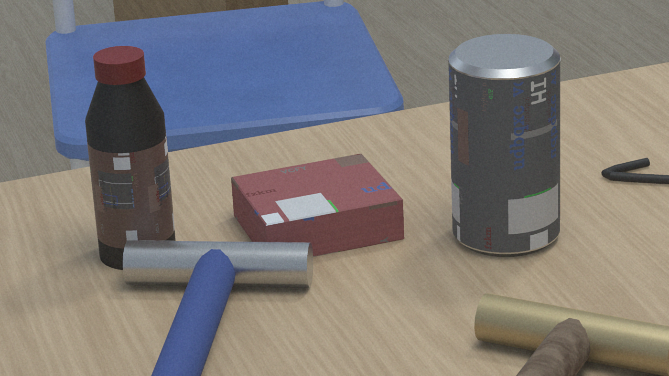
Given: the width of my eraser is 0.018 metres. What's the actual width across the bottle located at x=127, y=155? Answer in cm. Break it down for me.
Distance from the camera ≈ 119.7 cm
Opposite edges: (89, 161), (167, 153)
Size in pixels = √((167 - 89)² + (161 - 153)²) = 78 px
Focal length ≈ 2000 px
Physical size = distance from the camera × size in pixels / focal length = 119.7 × 78 / 2000 = 4.7 cm
